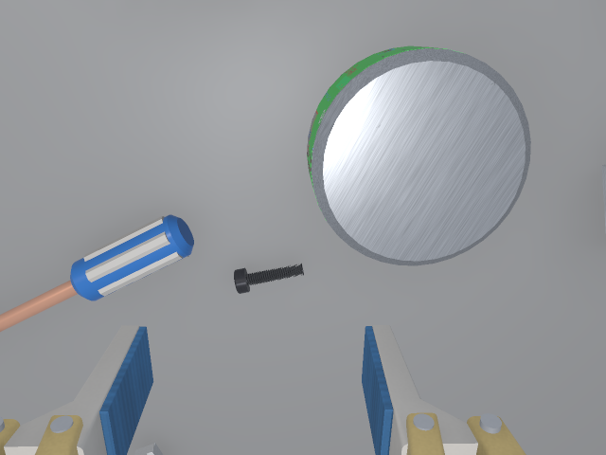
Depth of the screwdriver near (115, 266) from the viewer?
The range from the camera to the screwdriver near (115, 266) is 22 centimeters.

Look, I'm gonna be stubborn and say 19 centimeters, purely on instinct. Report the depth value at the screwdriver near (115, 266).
The z-distance from the camera to the screwdriver near (115, 266) is 22 centimeters.

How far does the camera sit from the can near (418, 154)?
Along the camera's viewing axis, the can near (418, 154) is 19 centimeters out.

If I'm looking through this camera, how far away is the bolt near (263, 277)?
The depth of the bolt near (263, 277) is 24 centimeters.

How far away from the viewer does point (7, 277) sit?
Point (7, 277) is at a depth of 24 centimeters.

